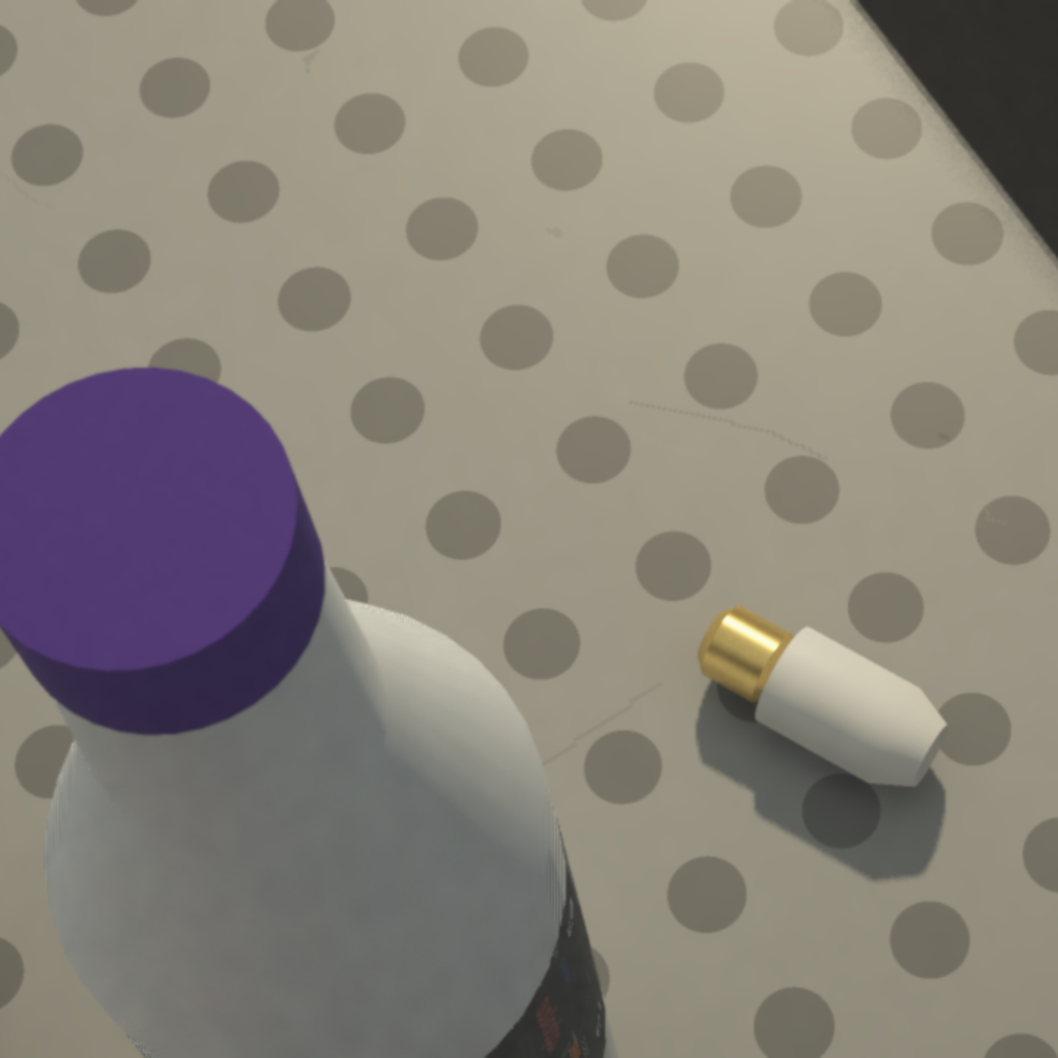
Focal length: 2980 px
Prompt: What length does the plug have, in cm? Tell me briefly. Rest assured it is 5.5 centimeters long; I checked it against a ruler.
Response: The longest visible dimension of the plug is 5.5 centimeters.

